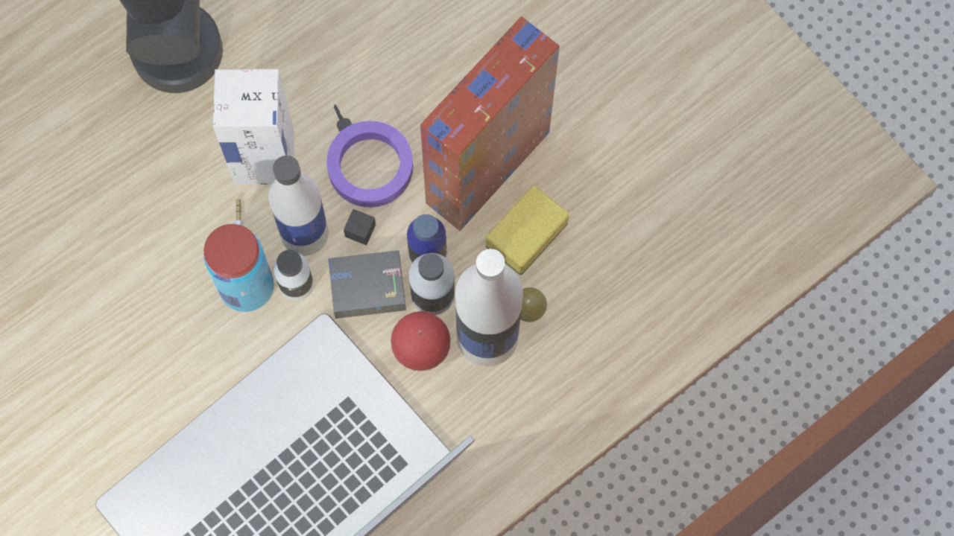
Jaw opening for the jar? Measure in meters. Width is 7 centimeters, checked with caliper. 0.07 m.
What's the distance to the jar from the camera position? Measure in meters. 2.12 m.
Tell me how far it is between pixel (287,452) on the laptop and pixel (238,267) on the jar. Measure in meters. 0.25 m.
